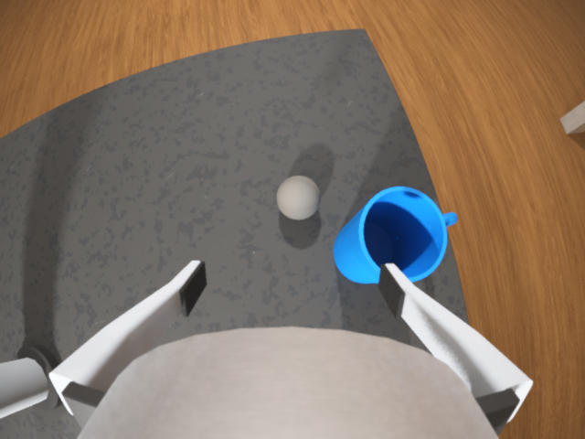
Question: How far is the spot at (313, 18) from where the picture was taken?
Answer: Roughly 1181 mm.

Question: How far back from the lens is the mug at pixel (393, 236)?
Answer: Roughly 288 mm.

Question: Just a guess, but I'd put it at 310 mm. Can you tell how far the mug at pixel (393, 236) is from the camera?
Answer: Roughly 288 mm.

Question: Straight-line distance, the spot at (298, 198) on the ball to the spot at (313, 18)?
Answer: Roughly 1303 mm.

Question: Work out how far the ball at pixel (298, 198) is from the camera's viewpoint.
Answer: Roughly 267 mm.

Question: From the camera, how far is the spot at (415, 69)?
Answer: Roughly 1128 mm.

